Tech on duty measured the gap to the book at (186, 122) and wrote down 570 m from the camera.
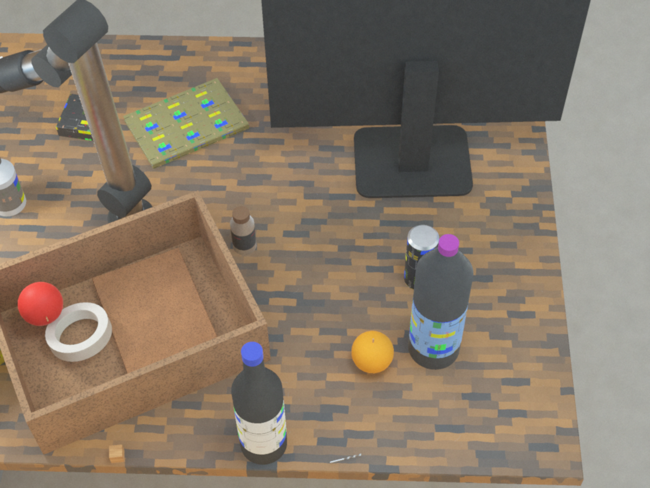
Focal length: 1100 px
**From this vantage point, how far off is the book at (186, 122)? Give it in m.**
It looks closer to 2.15 m, so I'd double-check that 570 m.

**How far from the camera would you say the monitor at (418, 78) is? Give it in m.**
1.87 m.

